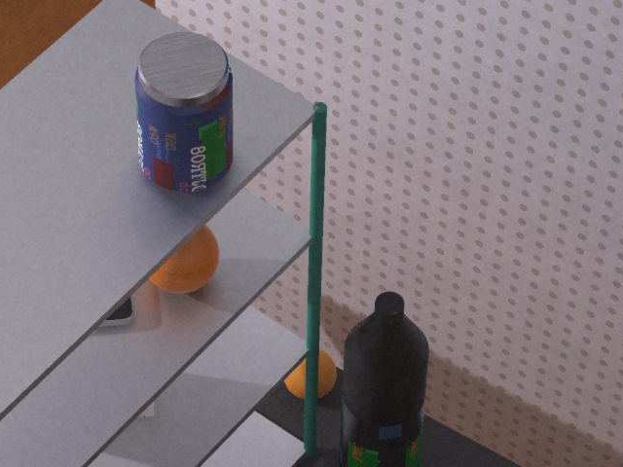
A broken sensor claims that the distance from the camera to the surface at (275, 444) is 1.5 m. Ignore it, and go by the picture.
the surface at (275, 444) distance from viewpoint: 2.99 m
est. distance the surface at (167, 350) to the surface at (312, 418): 0.37 m
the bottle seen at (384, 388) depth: 2.78 m
